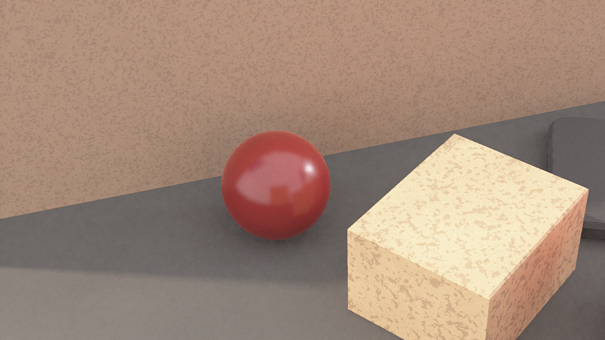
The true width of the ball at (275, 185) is 4 cm.
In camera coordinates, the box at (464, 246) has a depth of 36 cm.
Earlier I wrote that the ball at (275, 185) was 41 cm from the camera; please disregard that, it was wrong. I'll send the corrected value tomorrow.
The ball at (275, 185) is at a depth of 40 cm.
